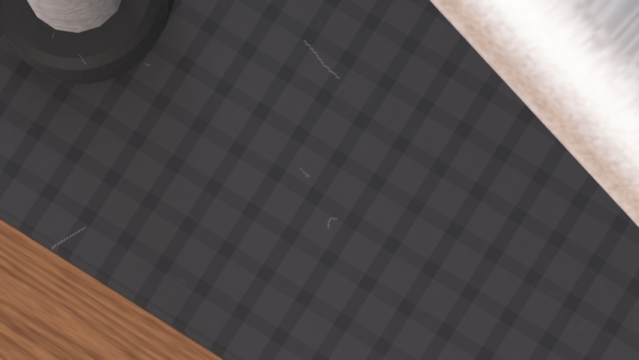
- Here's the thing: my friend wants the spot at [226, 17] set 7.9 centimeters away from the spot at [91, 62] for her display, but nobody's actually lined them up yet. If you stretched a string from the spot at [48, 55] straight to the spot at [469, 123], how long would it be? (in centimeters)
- 17.3 centimeters
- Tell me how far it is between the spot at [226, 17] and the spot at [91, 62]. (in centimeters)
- 6.7 centimeters
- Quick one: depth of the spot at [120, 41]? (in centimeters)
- 97.3 centimeters
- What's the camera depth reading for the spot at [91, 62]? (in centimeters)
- 97.4 centimeters
